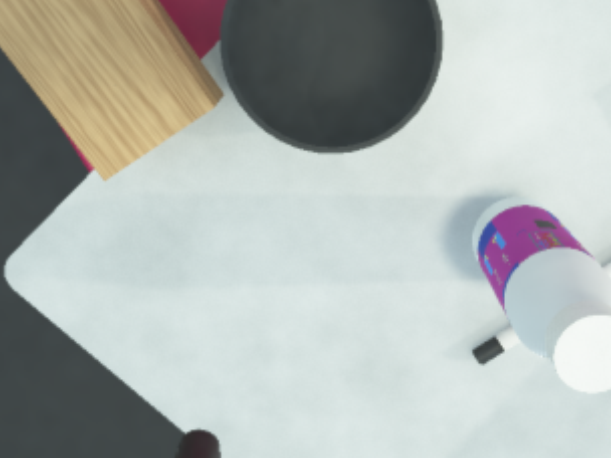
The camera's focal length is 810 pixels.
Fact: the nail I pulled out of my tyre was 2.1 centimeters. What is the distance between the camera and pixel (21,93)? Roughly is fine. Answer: 101 centimeters
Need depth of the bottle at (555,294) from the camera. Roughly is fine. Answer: 30 centimeters
